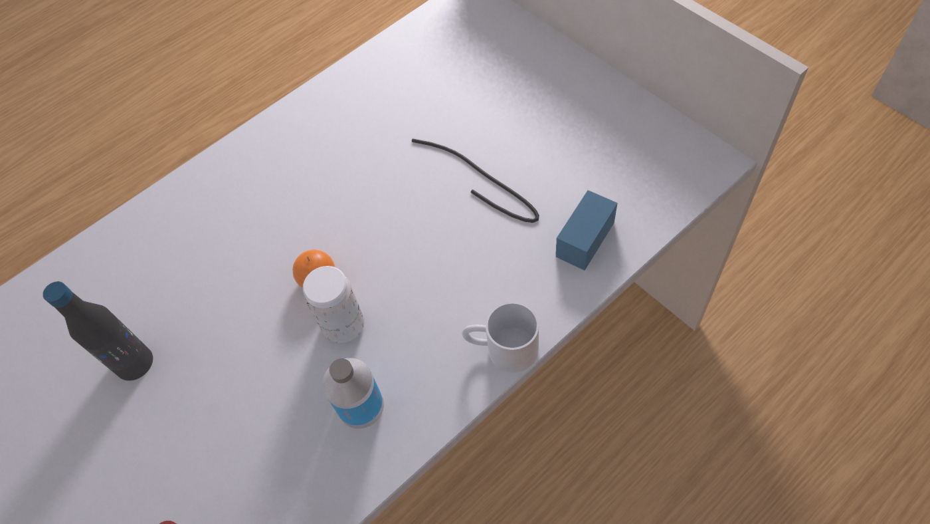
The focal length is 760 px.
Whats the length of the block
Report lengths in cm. about 12 centimetres
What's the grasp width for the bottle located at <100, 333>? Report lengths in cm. about 5.8 centimetres
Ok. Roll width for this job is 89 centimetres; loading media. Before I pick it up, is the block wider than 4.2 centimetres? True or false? true
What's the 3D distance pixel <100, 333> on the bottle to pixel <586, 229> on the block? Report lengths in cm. about 72.1 centimetres
